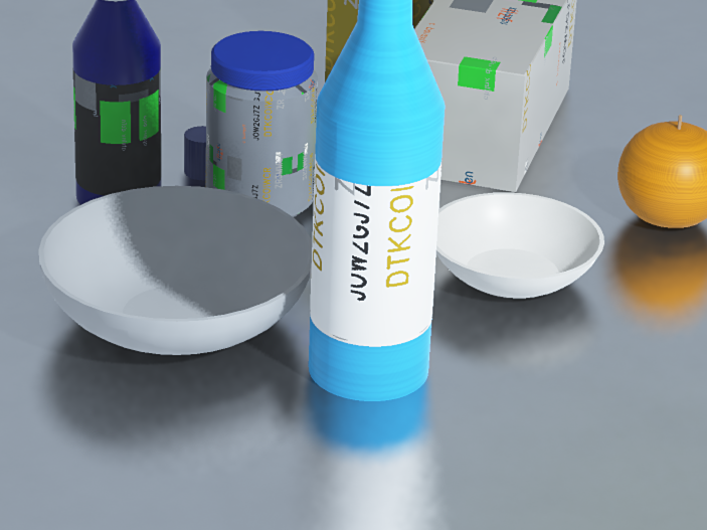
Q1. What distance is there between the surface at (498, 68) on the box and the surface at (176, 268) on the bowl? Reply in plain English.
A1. Estimated: 28 centimetres.

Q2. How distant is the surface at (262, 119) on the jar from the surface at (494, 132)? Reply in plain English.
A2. That's roughly 18 centimetres.

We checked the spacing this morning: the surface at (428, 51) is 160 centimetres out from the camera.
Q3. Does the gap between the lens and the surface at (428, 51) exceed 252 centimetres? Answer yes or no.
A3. no

